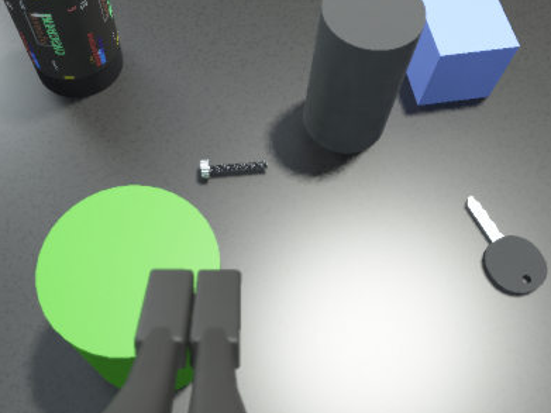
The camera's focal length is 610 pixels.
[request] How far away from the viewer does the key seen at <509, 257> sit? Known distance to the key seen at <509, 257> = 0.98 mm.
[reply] 0.98 mm can't be right. It looks like about 280 mm.
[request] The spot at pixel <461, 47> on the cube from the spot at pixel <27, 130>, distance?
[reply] approximately 215 mm
